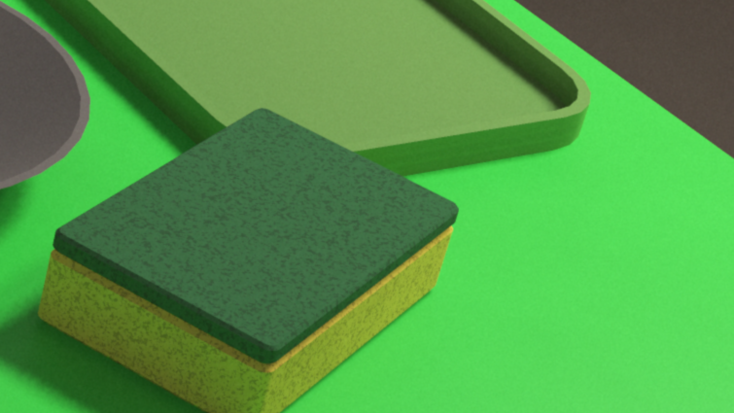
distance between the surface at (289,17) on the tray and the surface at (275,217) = 186mm
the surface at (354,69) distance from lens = 812mm
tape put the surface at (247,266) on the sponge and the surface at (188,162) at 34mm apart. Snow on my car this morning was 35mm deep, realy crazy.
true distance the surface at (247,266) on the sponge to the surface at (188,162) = 34mm
